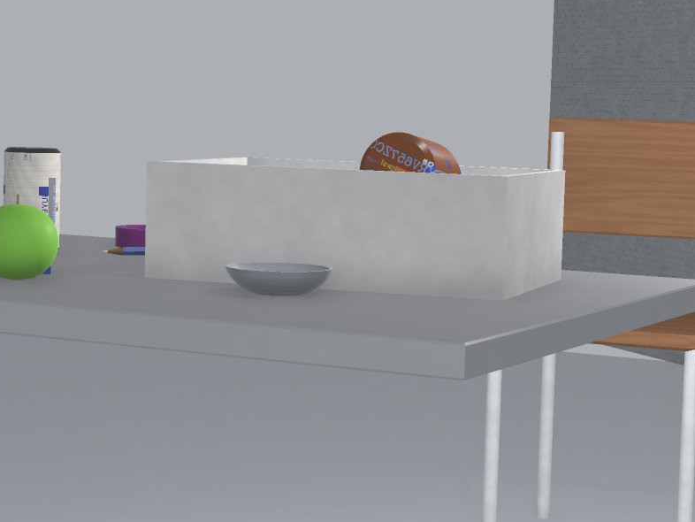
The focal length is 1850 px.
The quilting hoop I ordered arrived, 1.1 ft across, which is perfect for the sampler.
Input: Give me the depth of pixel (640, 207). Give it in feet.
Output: 12.5 ft
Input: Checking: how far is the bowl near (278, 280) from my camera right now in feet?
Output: 5.7 ft
